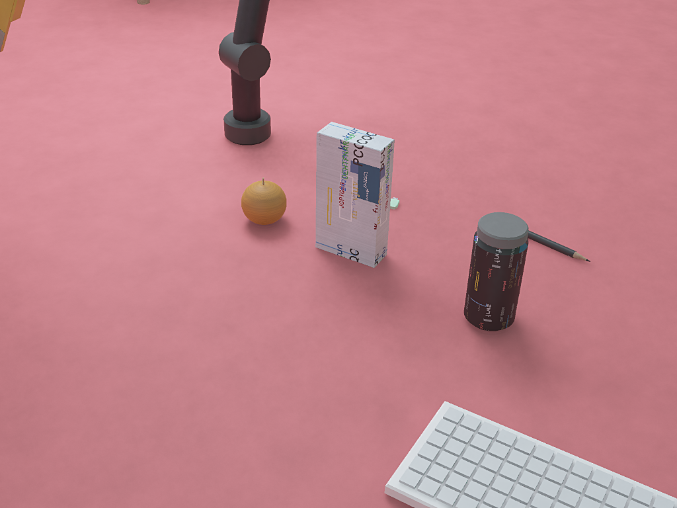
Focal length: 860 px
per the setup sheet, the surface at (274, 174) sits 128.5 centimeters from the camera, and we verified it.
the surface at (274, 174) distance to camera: 128.5 centimeters
